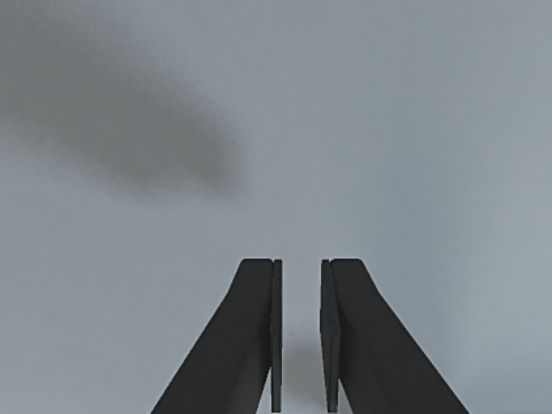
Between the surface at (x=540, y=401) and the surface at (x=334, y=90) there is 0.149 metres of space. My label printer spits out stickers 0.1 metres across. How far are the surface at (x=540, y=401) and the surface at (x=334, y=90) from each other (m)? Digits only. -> 0.149
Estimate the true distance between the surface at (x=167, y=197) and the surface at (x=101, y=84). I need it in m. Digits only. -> 0.041
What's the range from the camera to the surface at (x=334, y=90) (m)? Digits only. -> 0.152
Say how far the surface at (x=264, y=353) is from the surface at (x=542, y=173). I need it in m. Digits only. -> 0.112
